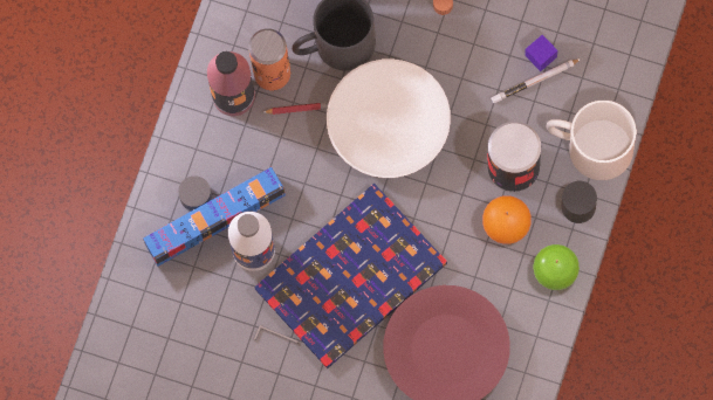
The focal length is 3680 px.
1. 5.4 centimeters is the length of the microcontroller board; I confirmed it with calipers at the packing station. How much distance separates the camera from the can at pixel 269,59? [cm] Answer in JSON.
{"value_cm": 513}
